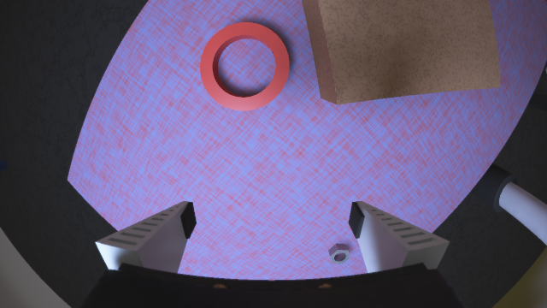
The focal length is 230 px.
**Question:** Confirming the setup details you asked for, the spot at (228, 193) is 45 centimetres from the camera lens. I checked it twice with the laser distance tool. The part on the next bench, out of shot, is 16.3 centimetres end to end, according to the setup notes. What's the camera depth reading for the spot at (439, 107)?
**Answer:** 37.9 centimetres.

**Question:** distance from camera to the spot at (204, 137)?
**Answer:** 41.6 centimetres.

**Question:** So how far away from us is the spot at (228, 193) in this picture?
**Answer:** 45 centimetres.

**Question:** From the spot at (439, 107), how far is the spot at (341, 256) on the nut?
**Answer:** 39.5 centimetres.

